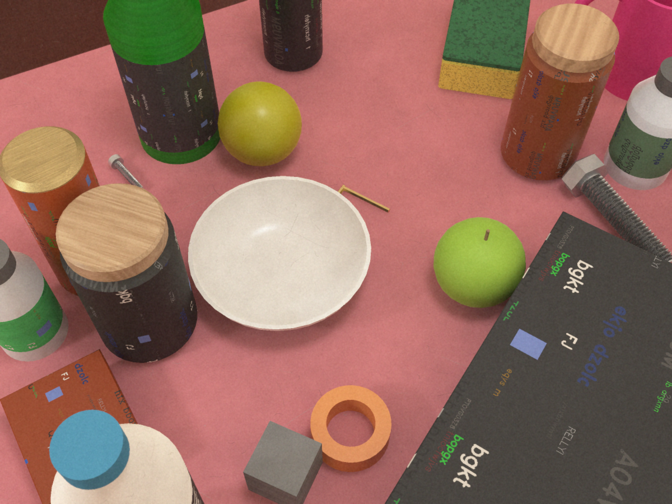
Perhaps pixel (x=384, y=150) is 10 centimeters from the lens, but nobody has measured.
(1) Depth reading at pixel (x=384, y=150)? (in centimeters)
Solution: 67.3 centimeters
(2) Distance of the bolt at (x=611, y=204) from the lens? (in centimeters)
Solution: 61.4 centimeters
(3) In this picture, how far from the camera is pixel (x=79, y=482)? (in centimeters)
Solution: 32.7 centimeters
